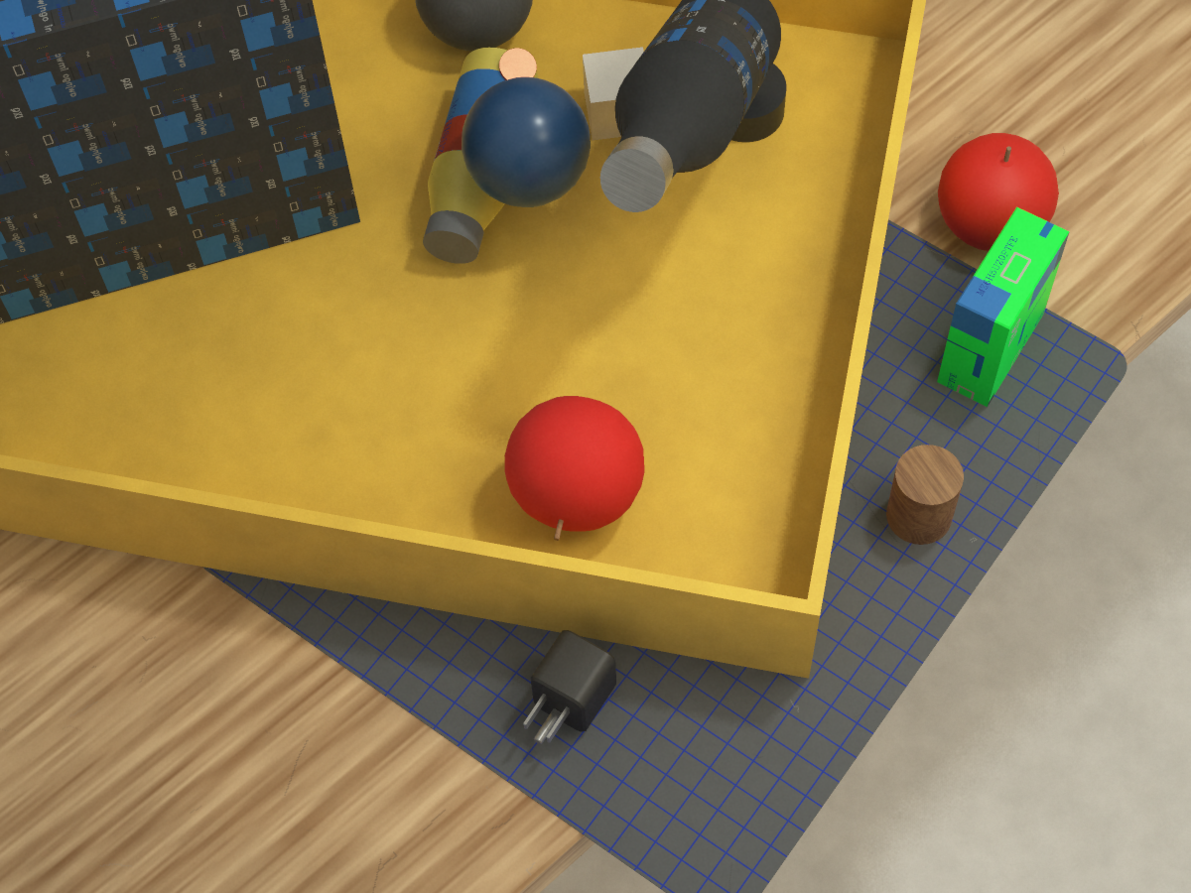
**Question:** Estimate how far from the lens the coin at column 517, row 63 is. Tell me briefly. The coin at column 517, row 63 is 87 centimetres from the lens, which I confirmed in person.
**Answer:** It's 87 centimetres.

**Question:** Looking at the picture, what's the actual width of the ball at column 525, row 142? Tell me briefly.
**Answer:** 5 centimetres

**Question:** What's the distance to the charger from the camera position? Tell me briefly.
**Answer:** That's 74 centimetres.

